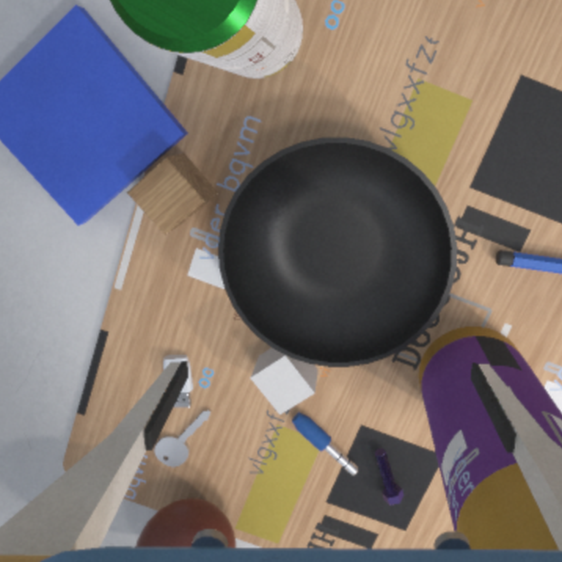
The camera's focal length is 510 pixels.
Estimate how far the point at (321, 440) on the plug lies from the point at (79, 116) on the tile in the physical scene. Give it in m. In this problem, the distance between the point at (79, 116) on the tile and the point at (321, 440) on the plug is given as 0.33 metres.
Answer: According to the information above, 0.33 metres.
